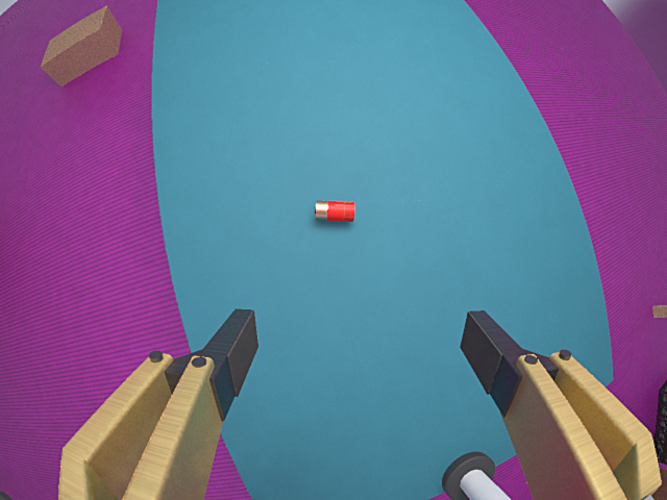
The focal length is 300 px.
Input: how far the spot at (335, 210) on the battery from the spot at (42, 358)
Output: ~169 cm
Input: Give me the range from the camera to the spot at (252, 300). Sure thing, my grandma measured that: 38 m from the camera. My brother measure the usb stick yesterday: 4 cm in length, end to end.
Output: That 38 m doesn't fit this picture. I'd estimate 38 cm.
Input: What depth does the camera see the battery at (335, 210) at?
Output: Around 38 cm.
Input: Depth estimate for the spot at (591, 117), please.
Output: Estimated at 137 cm.
